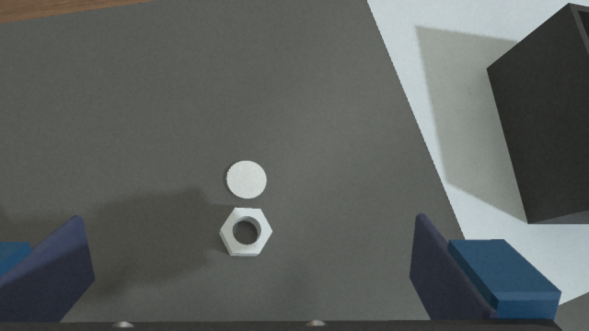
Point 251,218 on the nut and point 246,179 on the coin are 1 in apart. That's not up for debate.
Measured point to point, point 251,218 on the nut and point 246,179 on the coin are 1 in apart.
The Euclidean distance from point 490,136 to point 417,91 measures 2.6 in.
